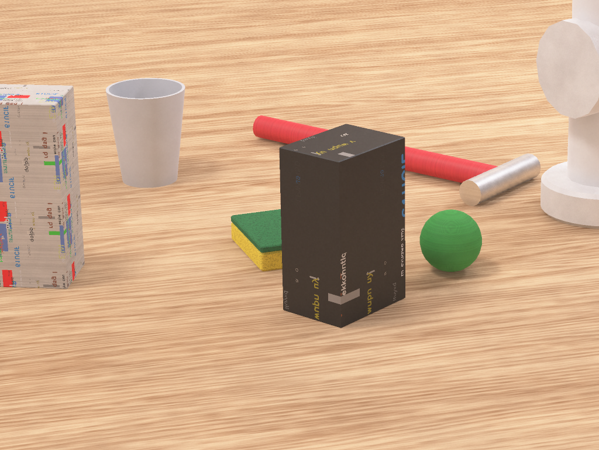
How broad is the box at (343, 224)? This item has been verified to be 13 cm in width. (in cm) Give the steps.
Physical size ~ 13.0 cm, as given
No estimate is needed, so the answer is 13.0 cm.
